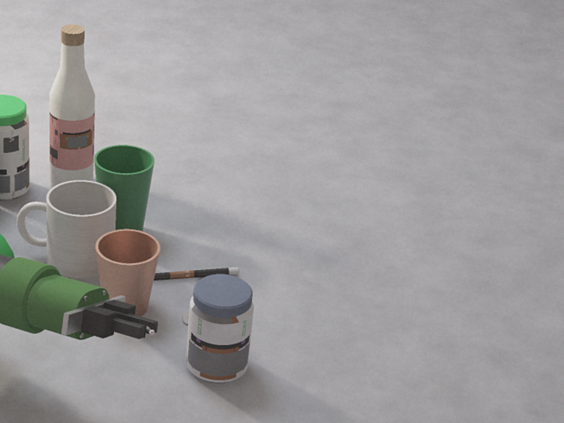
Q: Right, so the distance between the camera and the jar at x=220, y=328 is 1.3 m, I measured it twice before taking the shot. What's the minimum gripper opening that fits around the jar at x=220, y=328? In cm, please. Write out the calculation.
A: Distance from the camera ≈ 130.0 cm, as given
Endpoints: (188, 325), (251, 331)
Size in pixels = √((251 − 188)² + (331 − 325)²) = 63 px
Focal length ≈ 1250 px
Physical size = distance from the camera × size in pixels / focal length = 130.0 × 63 / 1250 = 6.6 cm
